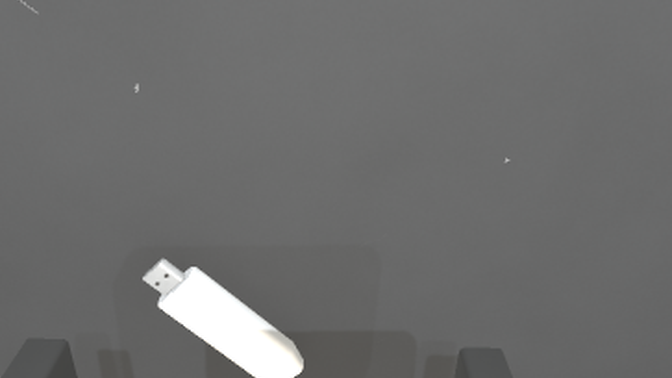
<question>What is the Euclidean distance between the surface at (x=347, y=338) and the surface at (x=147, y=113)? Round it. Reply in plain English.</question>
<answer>The surface at (x=347, y=338) and the surface at (x=147, y=113) are 0.08 m apart.</answer>
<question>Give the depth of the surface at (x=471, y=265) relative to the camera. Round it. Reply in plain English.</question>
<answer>Relative to the camera, the surface at (x=471, y=265) sits at a depth of 0.13 m.</answer>
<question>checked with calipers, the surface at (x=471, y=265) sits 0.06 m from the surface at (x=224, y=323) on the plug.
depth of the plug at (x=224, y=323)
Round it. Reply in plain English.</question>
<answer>Along the camera's viewing axis, the plug at (x=224, y=323) is 0.13 m out.</answer>
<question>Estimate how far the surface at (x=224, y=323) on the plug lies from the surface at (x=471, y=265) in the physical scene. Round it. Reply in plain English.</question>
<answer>The 3D distance between the surface at (x=224, y=323) on the plug and the surface at (x=471, y=265) comes to 0.06 m.</answer>
